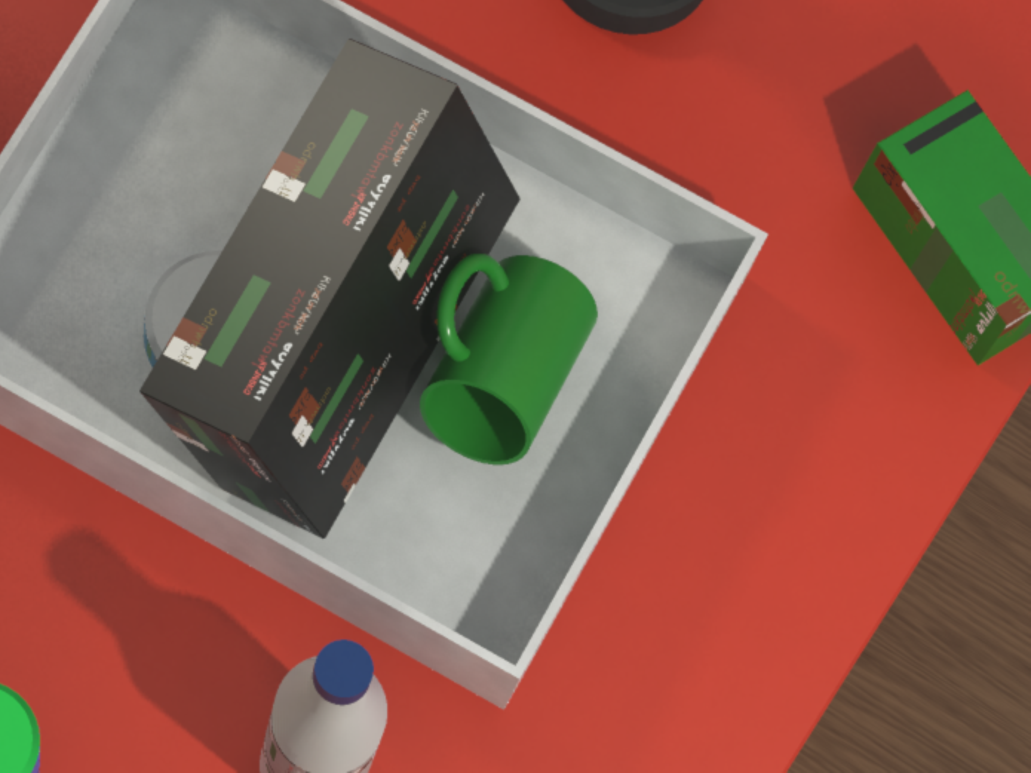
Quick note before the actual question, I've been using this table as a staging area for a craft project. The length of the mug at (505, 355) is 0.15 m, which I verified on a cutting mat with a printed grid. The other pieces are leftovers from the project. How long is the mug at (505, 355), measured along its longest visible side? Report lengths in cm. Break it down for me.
Real size ≈ 15.0 cm, as given
No estimate is needed, so the answer is 15.0 cm.
